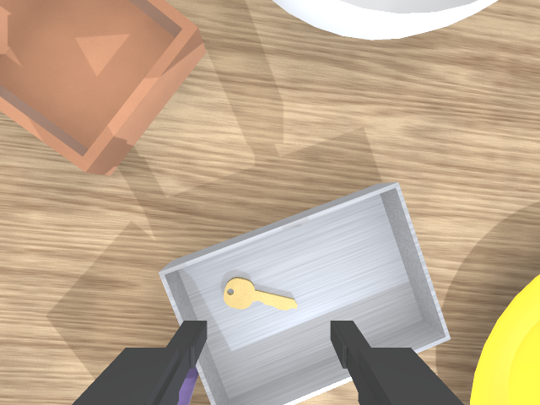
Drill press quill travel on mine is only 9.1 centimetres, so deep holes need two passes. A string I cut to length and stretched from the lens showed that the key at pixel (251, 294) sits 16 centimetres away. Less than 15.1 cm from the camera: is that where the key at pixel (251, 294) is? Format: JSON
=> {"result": false}
